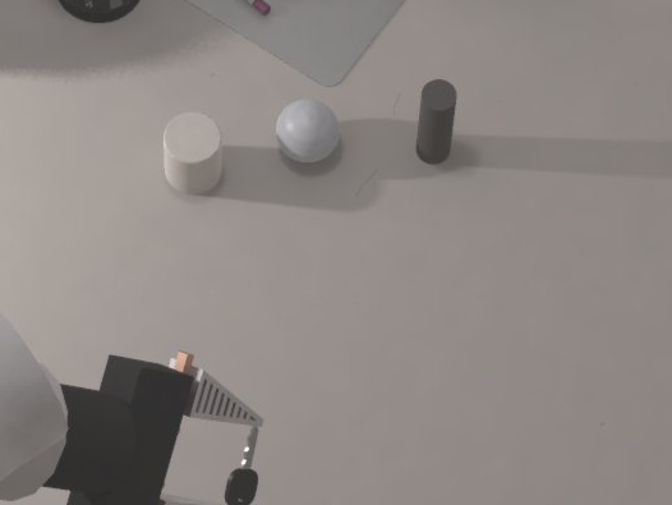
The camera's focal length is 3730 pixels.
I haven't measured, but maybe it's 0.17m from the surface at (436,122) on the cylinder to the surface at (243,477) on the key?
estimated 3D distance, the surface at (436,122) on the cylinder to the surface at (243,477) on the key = 0.3m
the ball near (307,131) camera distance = 2.48m
